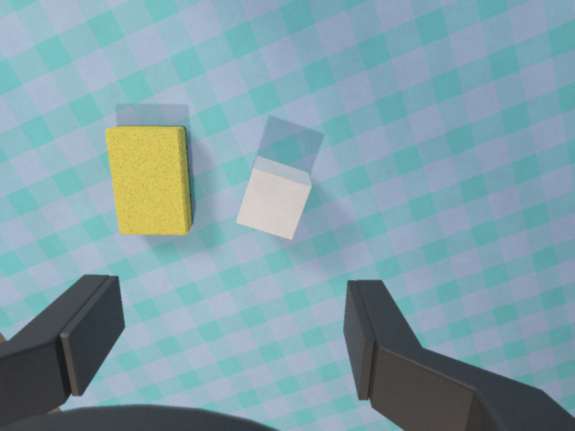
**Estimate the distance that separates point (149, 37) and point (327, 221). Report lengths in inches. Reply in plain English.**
That's roughly 10.2 in.

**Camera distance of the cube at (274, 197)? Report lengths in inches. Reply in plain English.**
The cube at (274, 197) sits about 14.8 in away.

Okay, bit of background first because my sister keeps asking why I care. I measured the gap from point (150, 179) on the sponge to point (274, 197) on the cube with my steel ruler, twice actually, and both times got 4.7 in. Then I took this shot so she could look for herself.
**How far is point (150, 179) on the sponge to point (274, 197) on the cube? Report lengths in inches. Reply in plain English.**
That's given as 4.7 in.

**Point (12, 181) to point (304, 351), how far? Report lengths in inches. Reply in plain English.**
It comes to 14.3 in.

